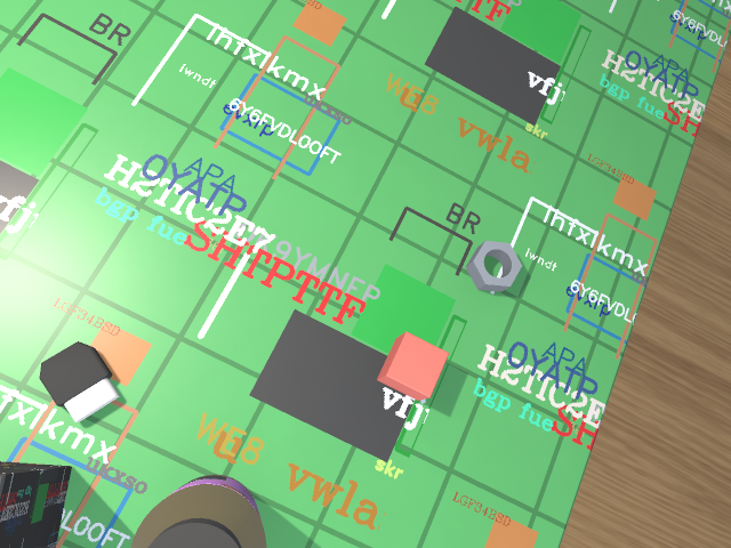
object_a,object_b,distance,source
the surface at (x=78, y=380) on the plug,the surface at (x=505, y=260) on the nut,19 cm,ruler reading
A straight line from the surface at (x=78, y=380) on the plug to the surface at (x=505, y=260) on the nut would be 19 cm long.
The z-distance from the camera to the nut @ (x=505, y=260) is 30.8 cm.
